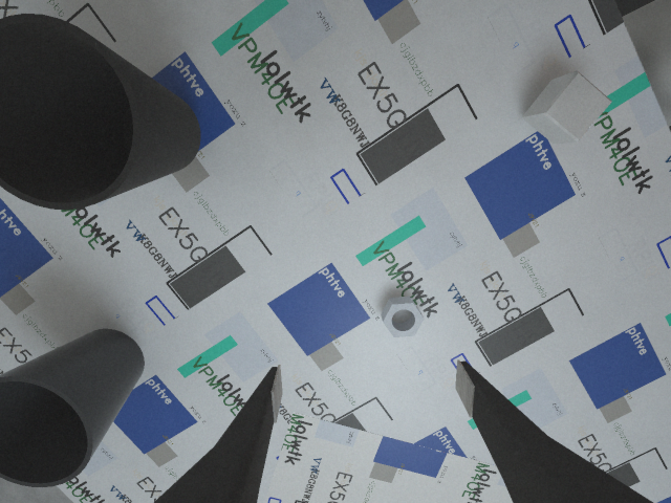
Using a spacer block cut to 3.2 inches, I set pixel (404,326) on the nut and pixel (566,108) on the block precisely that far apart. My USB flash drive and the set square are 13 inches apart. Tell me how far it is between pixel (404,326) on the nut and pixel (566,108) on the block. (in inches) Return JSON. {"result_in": 3.2}
